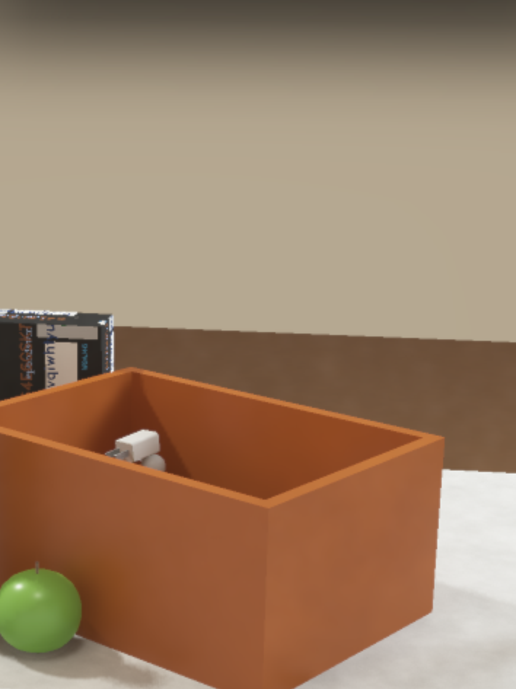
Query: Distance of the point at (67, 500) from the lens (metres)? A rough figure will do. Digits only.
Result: 1.3
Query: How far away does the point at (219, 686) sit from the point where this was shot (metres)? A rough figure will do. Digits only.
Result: 1.2
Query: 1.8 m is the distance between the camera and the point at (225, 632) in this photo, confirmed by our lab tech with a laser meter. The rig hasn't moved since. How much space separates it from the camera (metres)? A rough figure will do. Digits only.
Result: 1.8
